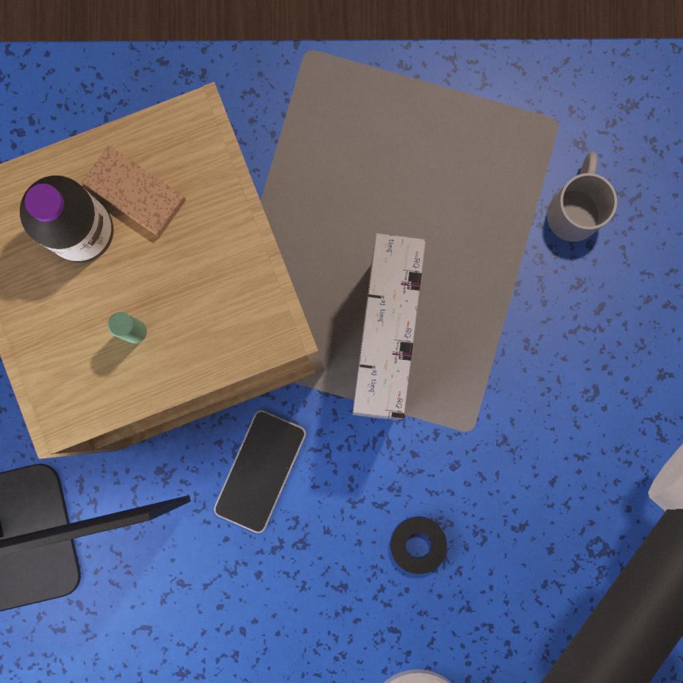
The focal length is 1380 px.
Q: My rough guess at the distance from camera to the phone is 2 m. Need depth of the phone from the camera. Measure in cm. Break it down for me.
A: Physical size ≈ 14.4 cm
Edges: (237, 523), (283, 418)
Apparent size = √((283 − 237)² + (523 − 418)²) = 115 px
Distance = focal length × physical size ÷ apparent size = 1380 × 14.4 ÷ 115 = 172.8 cm
